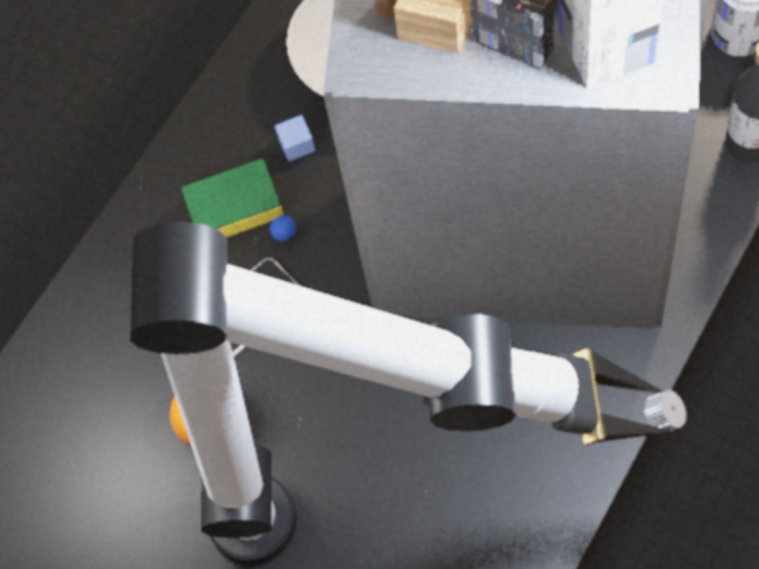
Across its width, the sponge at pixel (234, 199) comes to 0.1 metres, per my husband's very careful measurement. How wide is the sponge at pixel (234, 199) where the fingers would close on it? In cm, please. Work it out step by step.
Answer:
True size = 10.0 cm (as stated)
No estimate is needed, so the answer is 10.0 cm.
